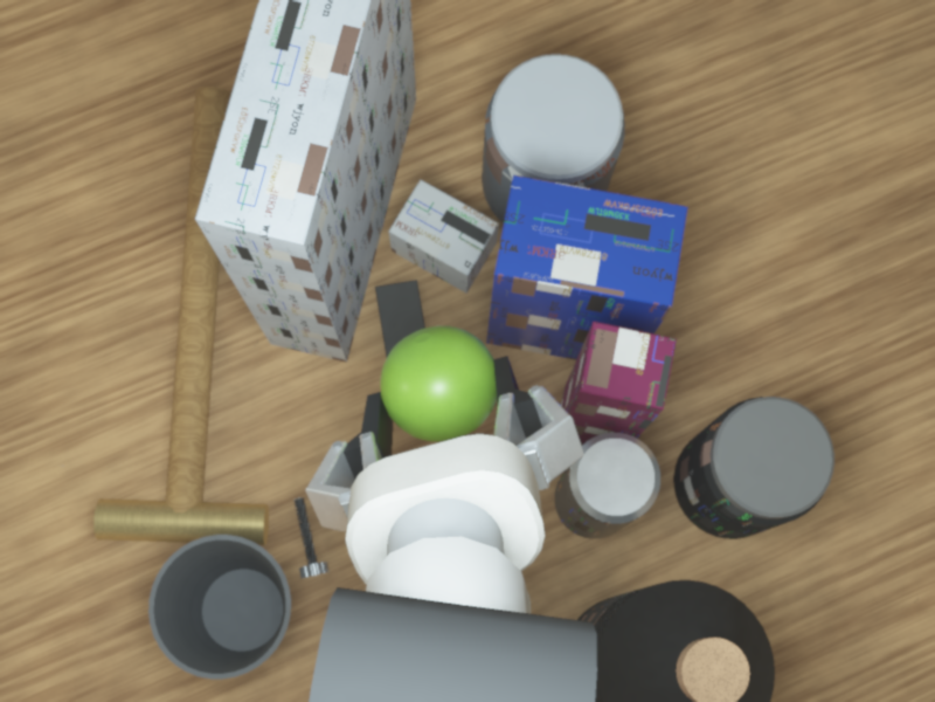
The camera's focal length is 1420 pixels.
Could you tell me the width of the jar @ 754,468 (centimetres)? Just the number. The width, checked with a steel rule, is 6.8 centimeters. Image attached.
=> 6.8
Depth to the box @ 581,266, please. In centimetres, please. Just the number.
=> 71
